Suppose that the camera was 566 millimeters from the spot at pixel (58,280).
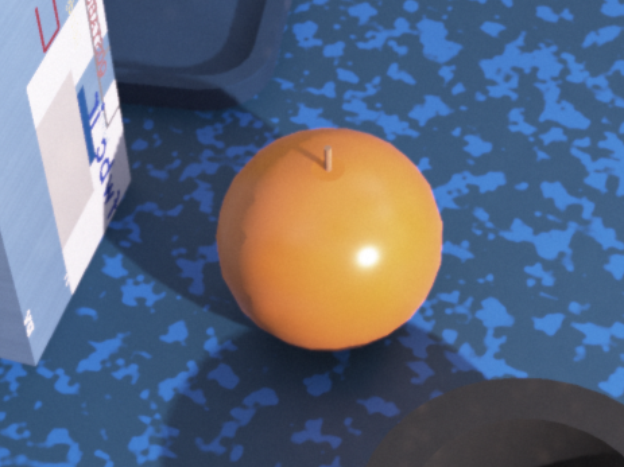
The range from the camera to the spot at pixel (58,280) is 566 millimeters.
